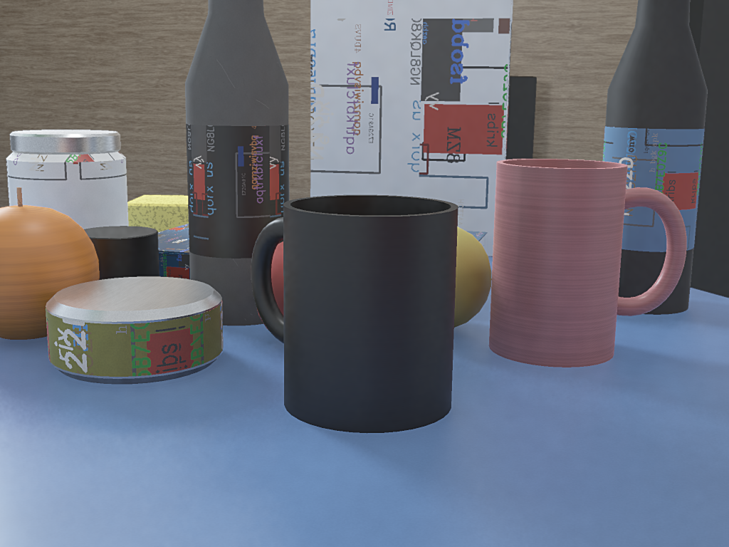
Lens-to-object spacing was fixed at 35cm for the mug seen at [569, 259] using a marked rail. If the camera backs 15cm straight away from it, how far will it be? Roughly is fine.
Going by the figure you gave, it's 50cm.
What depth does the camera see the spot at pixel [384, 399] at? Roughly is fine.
28cm.
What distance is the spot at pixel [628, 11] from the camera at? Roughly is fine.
The depth is 250cm.
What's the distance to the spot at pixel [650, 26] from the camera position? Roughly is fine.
That's 43cm.
